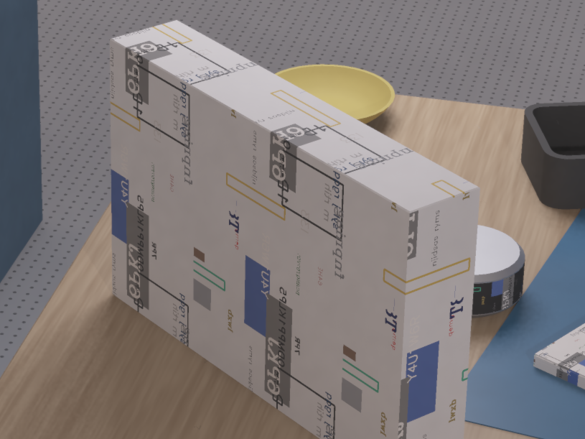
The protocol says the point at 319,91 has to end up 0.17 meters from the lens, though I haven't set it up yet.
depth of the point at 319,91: 2.13 meters
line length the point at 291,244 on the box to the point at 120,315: 0.22 meters
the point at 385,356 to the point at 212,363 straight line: 0.2 meters
